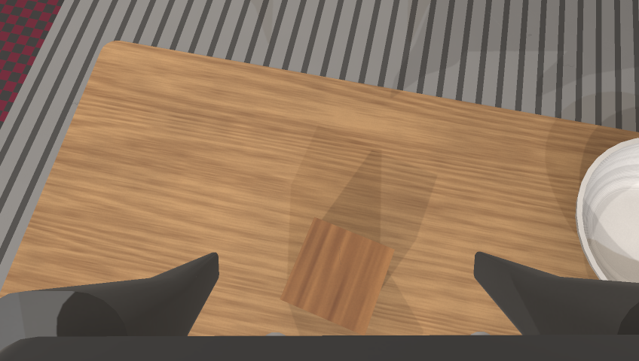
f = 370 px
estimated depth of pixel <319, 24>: 27.4 cm
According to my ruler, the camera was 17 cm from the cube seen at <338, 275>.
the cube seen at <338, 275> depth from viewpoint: 17 cm
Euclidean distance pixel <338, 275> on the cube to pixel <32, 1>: 144.4 cm
